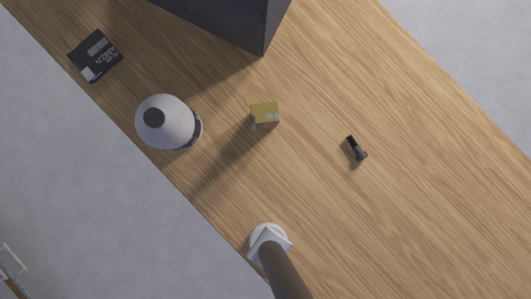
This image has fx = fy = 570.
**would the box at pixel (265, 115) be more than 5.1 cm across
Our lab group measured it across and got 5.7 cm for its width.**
yes

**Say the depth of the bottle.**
around 105.2 cm

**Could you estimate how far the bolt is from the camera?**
around 137.6 cm

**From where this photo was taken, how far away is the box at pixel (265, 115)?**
around 117.6 cm

